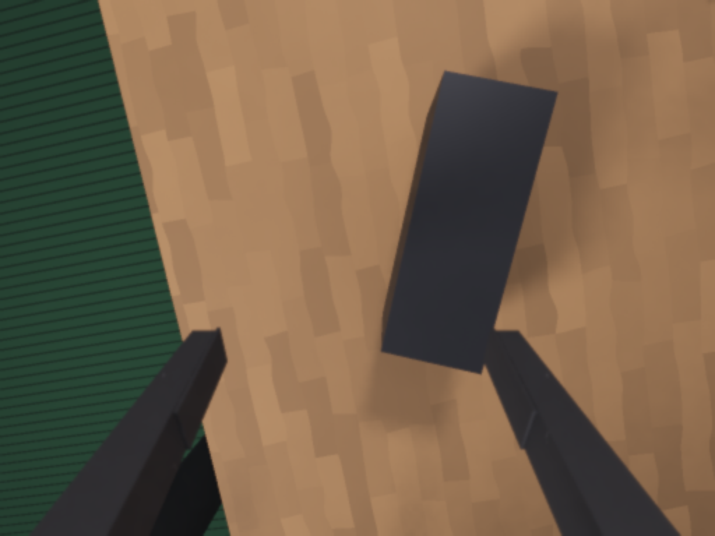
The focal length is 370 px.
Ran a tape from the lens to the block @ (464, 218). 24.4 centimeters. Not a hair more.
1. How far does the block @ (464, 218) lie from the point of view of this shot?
Using the given value, 24.4 centimeters.
